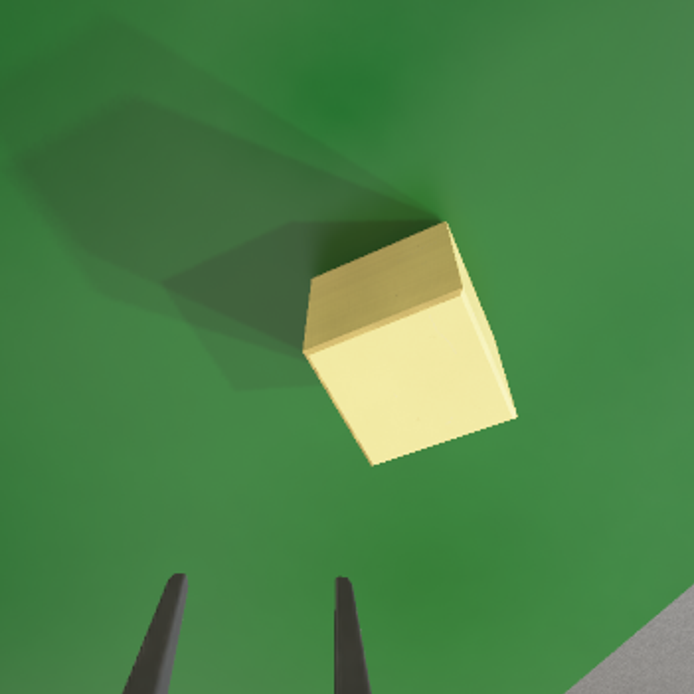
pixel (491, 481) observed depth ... 240 mm
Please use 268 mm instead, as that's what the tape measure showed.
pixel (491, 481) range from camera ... 268 mm
